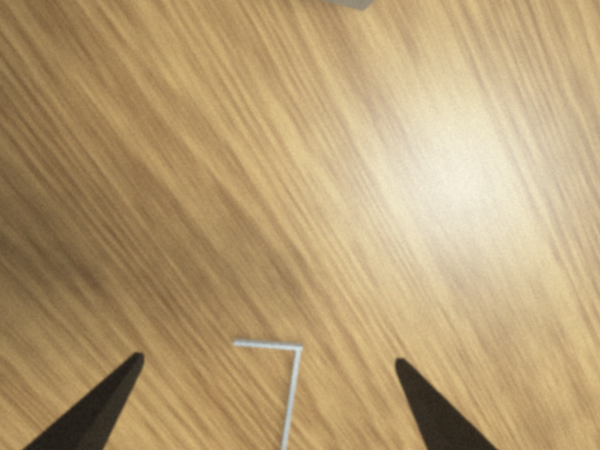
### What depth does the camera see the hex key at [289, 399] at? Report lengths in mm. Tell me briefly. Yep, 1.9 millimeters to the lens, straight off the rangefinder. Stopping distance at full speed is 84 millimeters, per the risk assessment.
1.9 millimeters can't be right. It looks like about 193 millimeters.

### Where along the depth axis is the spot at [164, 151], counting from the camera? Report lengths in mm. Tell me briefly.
About 164 millimeters.

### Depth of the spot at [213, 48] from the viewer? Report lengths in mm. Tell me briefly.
Its depth is about 157 millimeters.

